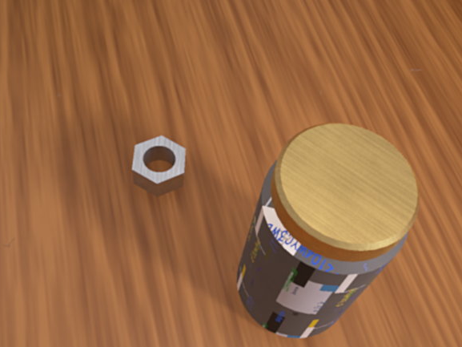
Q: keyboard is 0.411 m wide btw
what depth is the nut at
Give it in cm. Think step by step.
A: Physical size ≈ 3.1 cm
Endpoints: (133, 164), (183, 167)
Size in pixels = √((183 − 133)² + (167 − 164)²) = 50 px
Focal length ≈ 530 px
Distance from the camera = focal length × physical size / size in pixels = 530 × 3.1 / 50 = 32.9 cm
